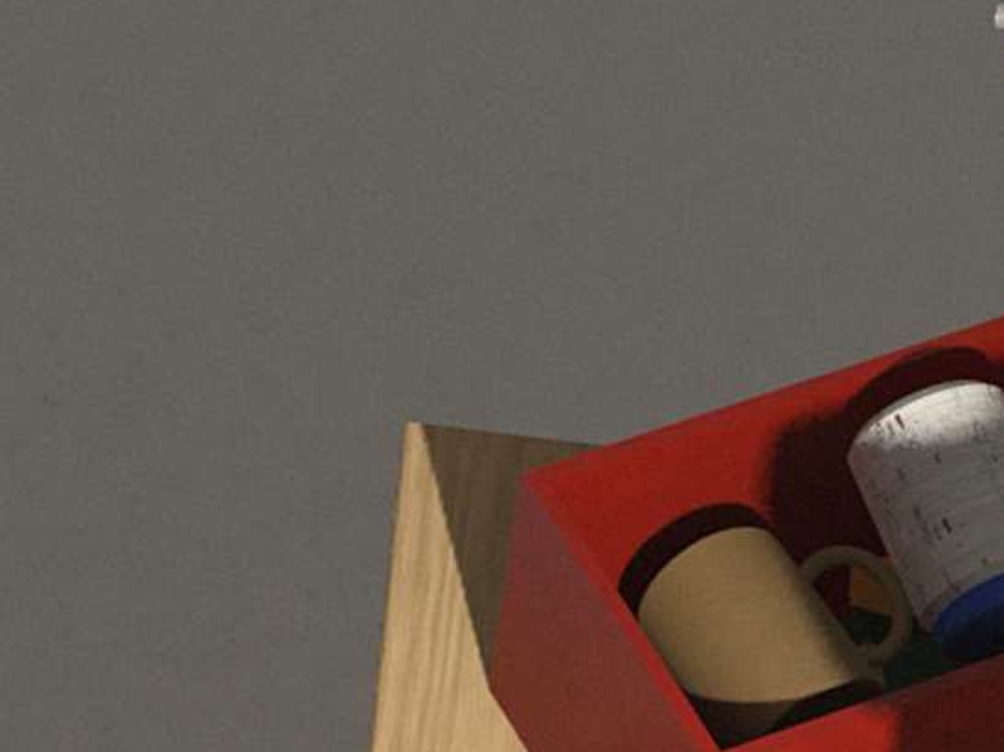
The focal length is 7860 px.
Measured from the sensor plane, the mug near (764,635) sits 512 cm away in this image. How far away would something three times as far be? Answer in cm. 1536 cm
